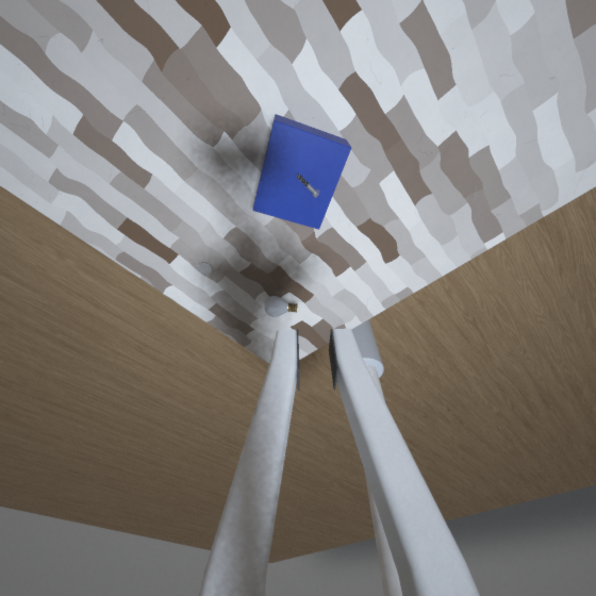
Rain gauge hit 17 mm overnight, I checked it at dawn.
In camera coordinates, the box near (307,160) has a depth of 348 mm.
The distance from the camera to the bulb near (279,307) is 501 mm.
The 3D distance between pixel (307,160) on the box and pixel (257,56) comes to 114 mm.
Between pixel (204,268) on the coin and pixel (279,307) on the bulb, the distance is 133 mm.
